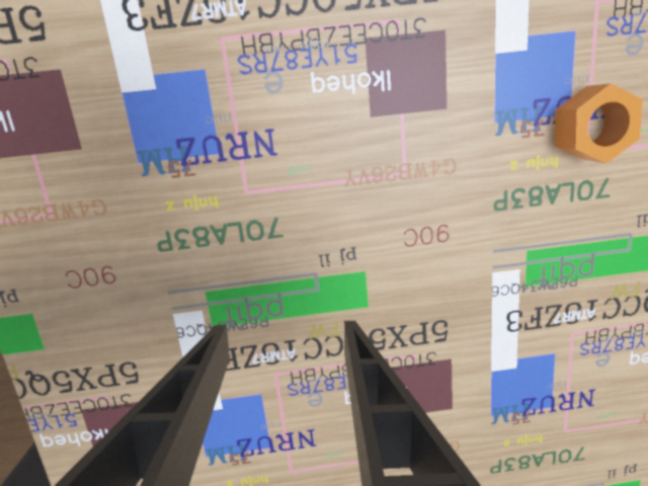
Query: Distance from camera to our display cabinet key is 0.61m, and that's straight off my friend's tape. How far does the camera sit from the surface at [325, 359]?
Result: 0.246m
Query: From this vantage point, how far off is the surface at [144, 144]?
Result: 0.205m
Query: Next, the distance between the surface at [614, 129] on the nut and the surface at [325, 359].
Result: 0.193m
